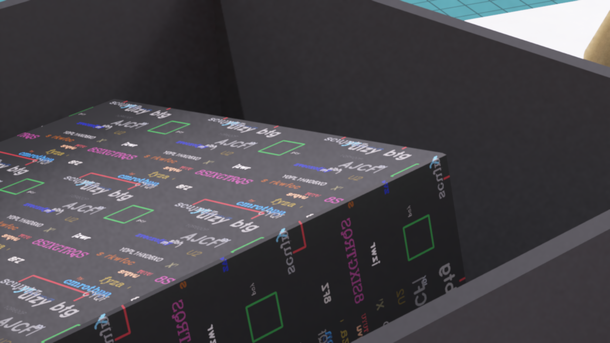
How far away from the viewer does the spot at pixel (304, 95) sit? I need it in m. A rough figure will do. 0.67 m
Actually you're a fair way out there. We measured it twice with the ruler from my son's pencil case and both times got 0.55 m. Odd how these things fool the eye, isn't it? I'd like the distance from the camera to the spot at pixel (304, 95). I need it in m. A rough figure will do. 0.55 m
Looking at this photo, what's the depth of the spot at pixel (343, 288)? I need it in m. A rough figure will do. 0.39 m
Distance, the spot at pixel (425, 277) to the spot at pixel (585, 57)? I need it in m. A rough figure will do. 0.13 m
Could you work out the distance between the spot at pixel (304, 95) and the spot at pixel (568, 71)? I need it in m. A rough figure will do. 0.12 m
